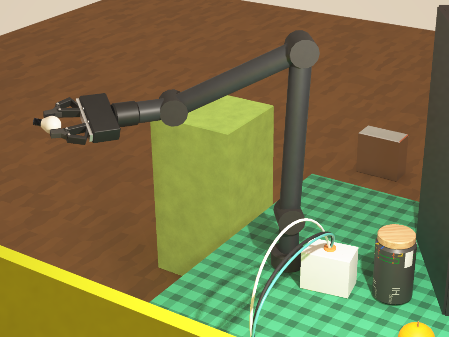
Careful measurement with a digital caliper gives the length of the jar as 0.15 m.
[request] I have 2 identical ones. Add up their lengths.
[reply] 0.3 m
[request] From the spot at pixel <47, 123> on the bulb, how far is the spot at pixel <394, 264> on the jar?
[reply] 0.67 m
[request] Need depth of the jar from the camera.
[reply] 1.59 m
